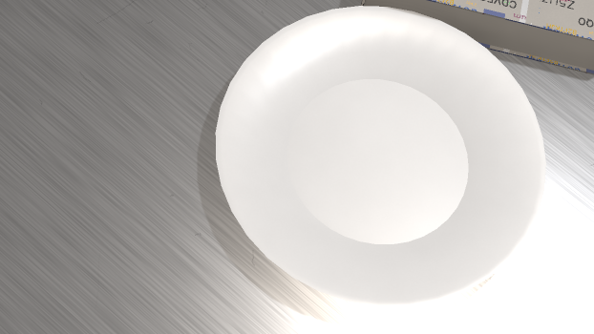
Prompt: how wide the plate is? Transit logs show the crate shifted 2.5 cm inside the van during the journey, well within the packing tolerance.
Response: 16 cm.

